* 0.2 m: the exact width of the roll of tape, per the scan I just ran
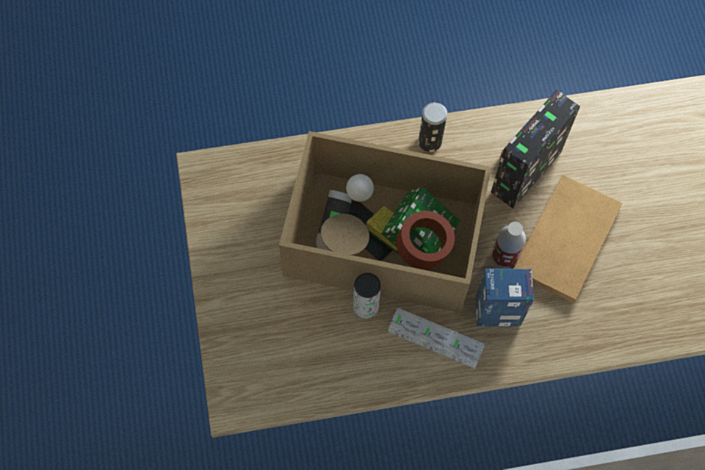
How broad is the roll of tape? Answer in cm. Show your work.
Real span = 20.0 cm (your figure)
Answer: 20.0 cm
